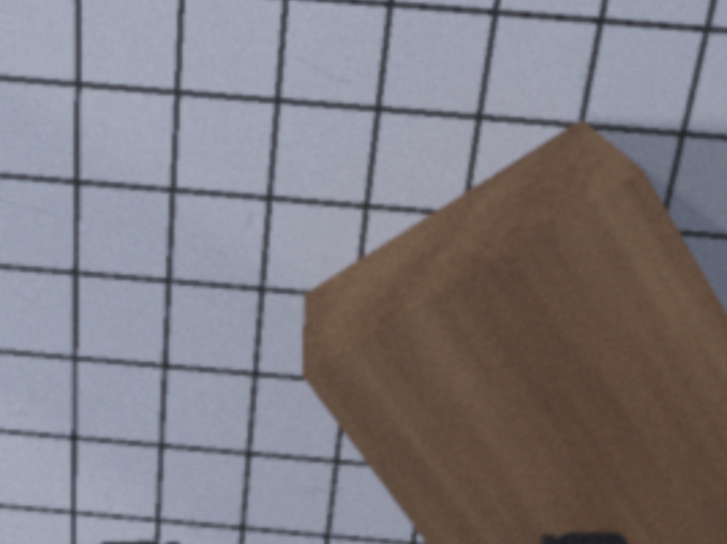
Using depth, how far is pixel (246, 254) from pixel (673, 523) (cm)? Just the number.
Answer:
8.8
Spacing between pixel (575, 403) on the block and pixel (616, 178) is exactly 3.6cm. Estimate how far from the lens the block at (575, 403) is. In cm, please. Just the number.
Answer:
17
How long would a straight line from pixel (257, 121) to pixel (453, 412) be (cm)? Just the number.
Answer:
6.3
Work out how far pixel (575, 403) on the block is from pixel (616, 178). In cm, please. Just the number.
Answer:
3.6
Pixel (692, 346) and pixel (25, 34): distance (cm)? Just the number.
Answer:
12.3
